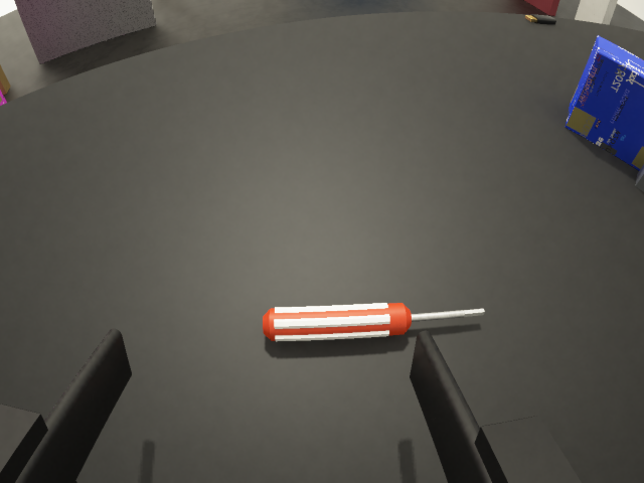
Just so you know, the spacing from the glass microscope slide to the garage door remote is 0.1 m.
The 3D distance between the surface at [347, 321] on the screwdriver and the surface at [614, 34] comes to 0.658 m.
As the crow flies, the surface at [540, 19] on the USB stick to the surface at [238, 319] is 0.517 m.
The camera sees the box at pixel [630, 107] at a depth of 0.212 m.
